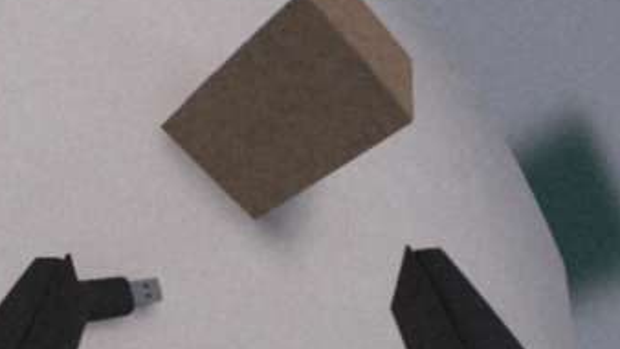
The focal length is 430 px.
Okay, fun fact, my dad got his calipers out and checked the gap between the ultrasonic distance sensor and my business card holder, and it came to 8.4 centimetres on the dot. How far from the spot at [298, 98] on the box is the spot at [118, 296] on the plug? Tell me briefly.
Roughly 9 centimetres in a straight line.
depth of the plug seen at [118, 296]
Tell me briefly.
Around 12 centimetres.
